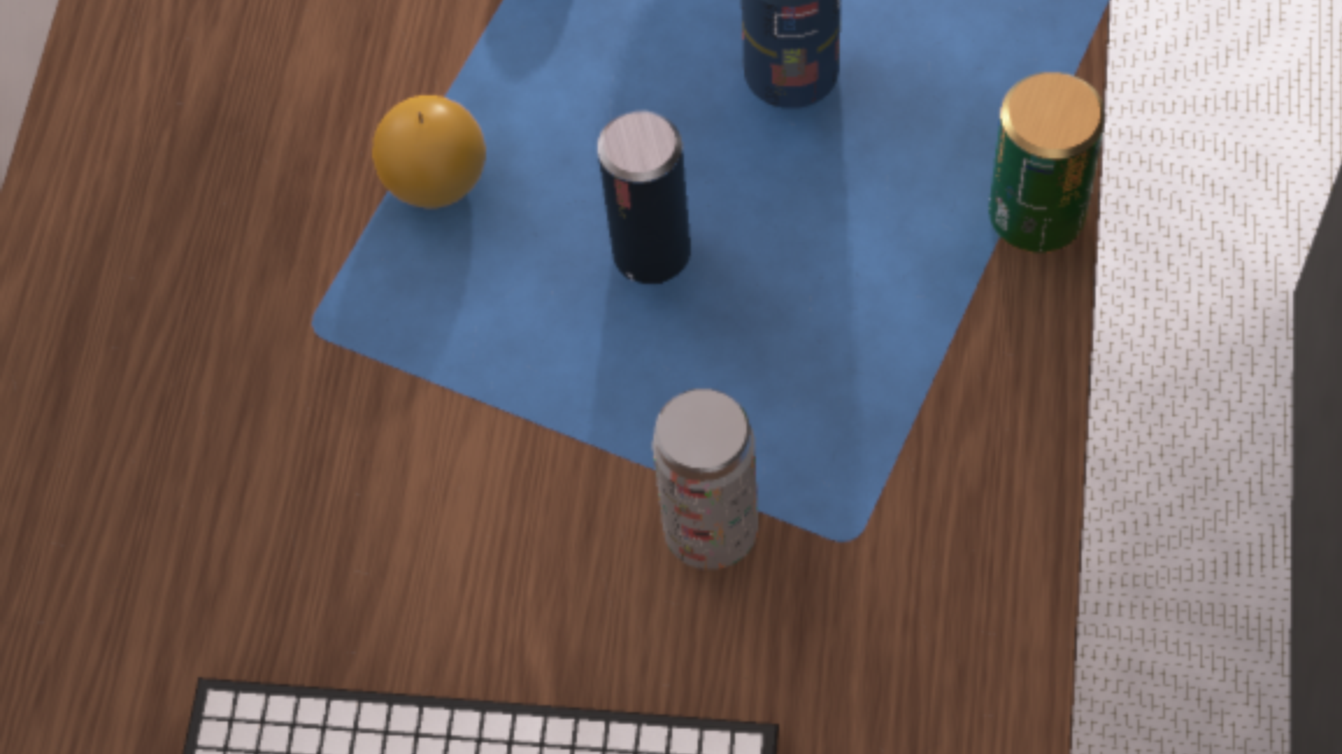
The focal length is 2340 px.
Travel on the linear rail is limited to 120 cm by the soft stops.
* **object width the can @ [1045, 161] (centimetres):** 6
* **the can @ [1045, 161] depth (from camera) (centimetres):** 147
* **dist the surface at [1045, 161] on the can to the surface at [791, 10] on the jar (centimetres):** 20
